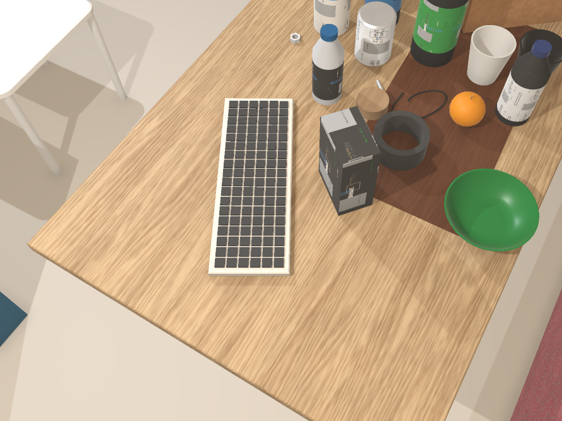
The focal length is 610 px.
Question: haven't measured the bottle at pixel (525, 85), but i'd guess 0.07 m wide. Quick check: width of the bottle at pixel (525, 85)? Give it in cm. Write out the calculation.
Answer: Distance ≈ 106.7 cm
Opposite edges: (509, 74), (542, 90)
Apparent size = √((542 − 509)² + (90 − 74)²) = 37 px
Physical size = distance × apparent size / focal length = 106.7 × 37 / 610 = 6.5 cm
